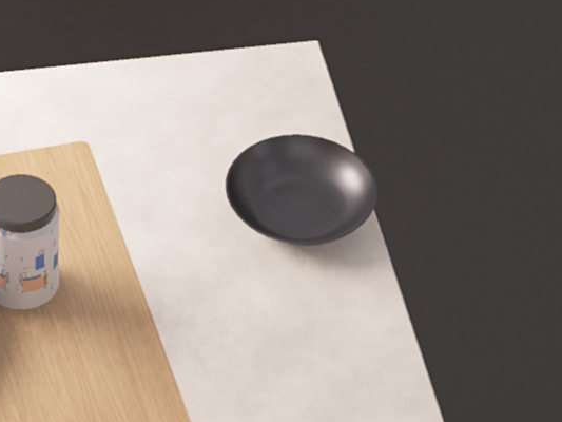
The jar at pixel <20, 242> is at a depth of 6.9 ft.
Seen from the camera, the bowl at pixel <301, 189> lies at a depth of 7.5 ft.
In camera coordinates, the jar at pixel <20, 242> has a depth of 6.9 ft.
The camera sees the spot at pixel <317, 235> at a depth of 7.3 ft.
